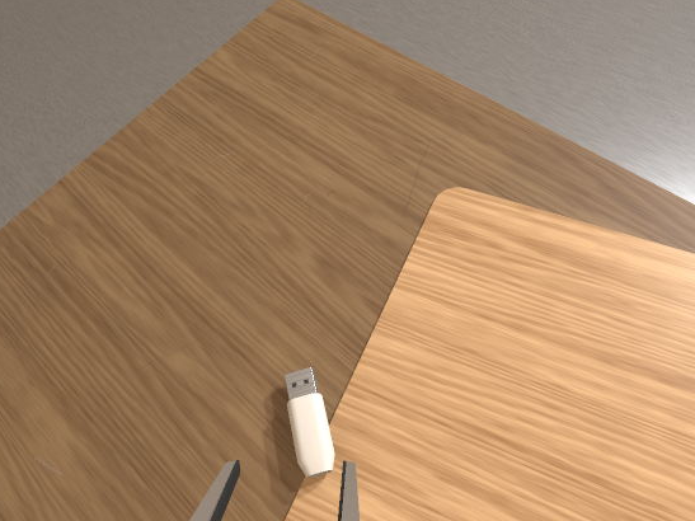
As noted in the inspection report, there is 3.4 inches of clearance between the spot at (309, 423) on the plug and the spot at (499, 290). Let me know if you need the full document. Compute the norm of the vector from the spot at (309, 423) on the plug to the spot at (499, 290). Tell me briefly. Using the given value, 3.4 inches.
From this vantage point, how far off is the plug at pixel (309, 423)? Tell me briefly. 7.3 inches.
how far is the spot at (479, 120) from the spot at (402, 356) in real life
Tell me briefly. Straight line: 4.6 inches.
